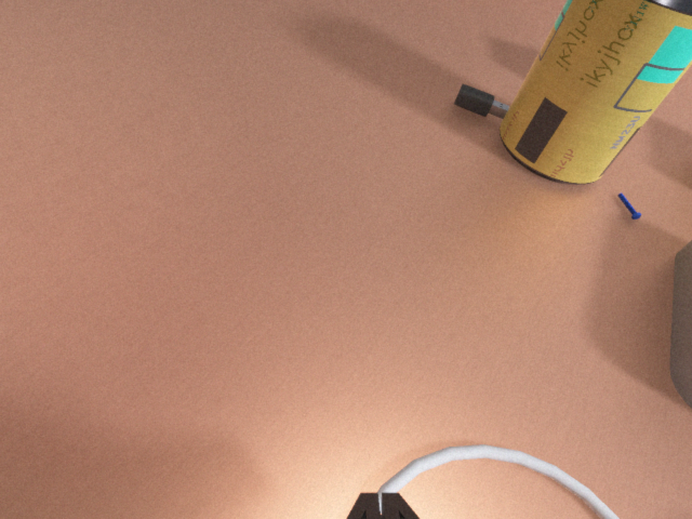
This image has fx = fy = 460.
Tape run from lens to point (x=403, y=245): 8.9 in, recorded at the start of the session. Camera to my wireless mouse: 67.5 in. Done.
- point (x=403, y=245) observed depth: 8.9 in
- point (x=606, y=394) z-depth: 7.7 in
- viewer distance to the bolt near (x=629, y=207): 11.3 in
